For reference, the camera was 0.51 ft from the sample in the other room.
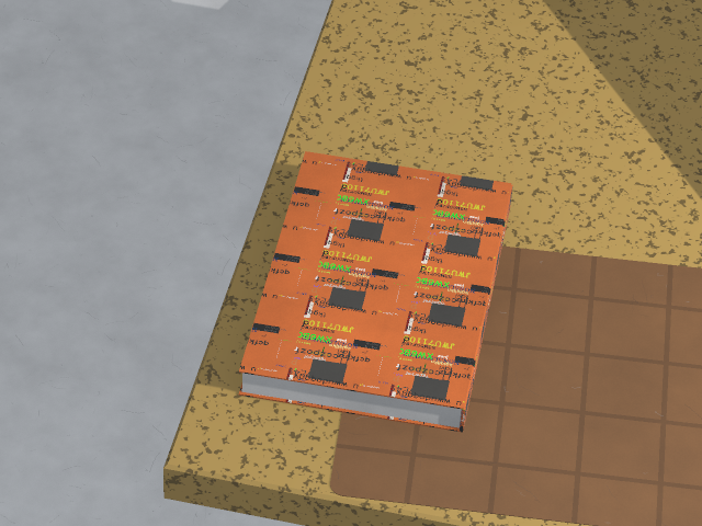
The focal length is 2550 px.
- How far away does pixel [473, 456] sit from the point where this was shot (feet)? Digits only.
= 4.6
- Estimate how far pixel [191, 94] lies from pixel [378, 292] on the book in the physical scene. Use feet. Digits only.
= 3.8
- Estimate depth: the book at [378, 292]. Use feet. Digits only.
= 4.8
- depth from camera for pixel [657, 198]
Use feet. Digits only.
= 5.1
